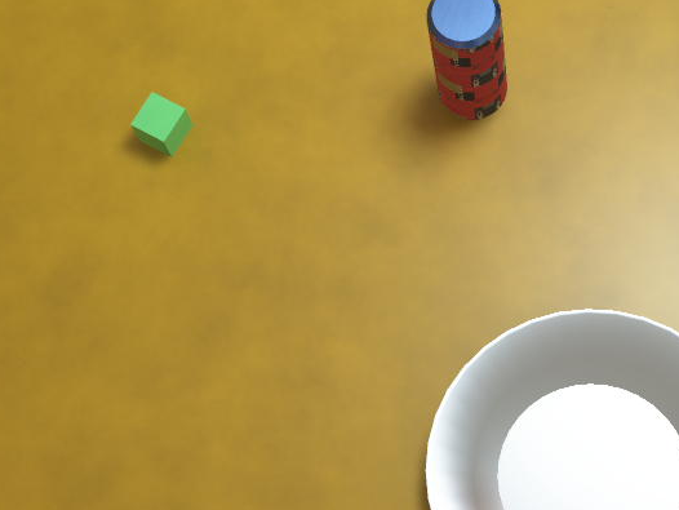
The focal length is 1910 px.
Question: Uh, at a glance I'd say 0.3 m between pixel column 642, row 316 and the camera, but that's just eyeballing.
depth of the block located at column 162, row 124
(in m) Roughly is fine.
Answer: approximately 1.5 m

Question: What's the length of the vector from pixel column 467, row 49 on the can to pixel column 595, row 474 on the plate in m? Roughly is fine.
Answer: approximately 0.3 m

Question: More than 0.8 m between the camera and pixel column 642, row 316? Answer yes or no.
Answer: yes

